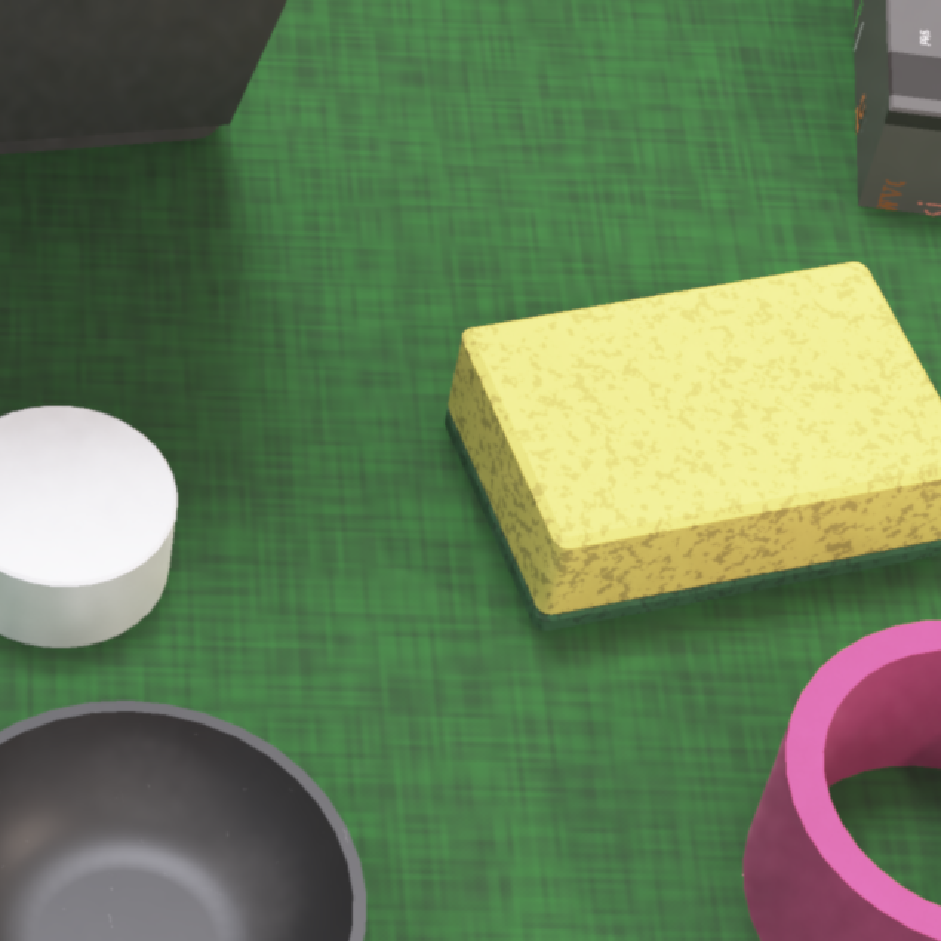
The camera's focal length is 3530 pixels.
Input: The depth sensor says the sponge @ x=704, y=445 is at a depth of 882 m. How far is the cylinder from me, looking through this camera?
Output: 866 mm
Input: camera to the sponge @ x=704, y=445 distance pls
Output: About 882 mm, going by the photo. Is 882 m a typo?
